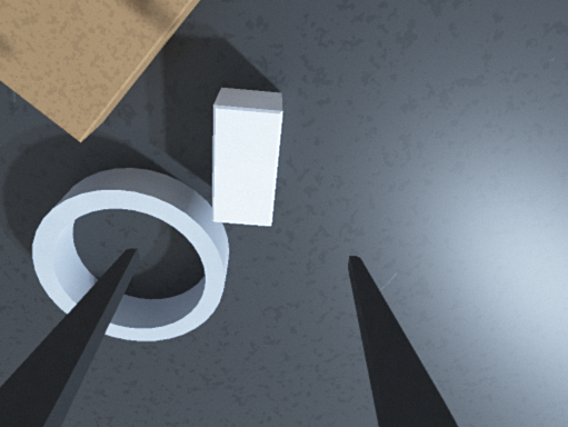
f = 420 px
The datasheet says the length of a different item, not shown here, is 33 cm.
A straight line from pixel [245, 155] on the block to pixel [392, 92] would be 7.4 cm long.
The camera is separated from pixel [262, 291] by 24.8 cm.
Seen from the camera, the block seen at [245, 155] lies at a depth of 17.4 cm.
